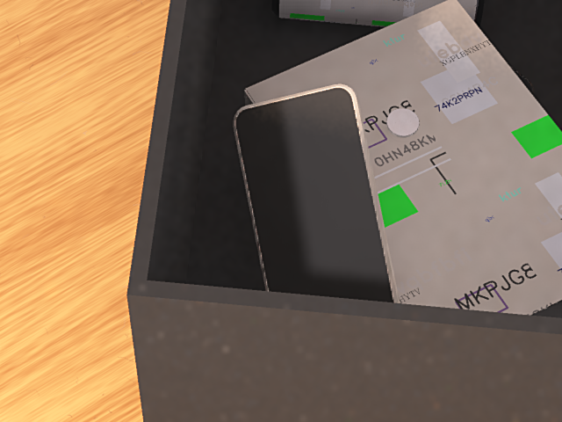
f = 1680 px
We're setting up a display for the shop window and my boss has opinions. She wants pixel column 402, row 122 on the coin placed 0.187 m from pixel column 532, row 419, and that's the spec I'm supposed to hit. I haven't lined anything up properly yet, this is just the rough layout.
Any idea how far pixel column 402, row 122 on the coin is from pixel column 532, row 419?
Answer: About 0.207 m
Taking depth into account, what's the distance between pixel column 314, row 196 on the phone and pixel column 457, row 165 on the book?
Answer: About 0.098 m
